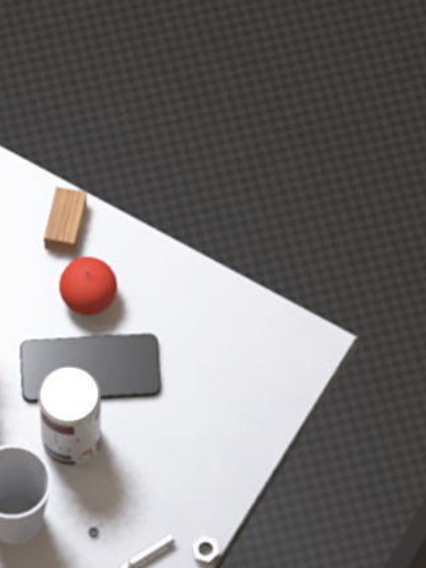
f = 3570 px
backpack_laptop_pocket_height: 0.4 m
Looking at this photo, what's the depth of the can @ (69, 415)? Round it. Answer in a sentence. The depth of the can @ (69, 415) is 3.8 m.
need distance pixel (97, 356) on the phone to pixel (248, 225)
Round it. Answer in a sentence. The vector from pixel (97, 356) on the phone to pixel (248, 225) has a length of 1 m.
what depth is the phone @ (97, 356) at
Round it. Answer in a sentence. Relative to the camera, the phone @ (97, 356) sits at a depth of 3.9 m.
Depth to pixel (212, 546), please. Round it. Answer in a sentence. Along the camera's viewing axis, pixel (212, 546) is 3.8 m out.
